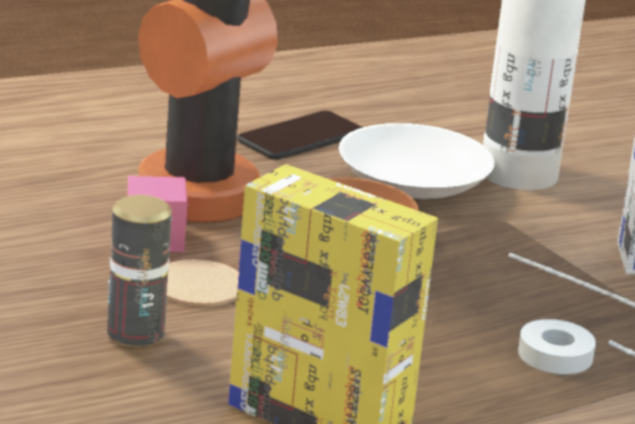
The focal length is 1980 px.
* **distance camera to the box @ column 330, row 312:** 1.63 m
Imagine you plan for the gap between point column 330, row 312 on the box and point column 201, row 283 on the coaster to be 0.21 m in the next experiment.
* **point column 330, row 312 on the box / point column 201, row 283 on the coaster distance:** 0.32 m
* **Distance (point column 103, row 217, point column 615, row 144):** 0.65 m
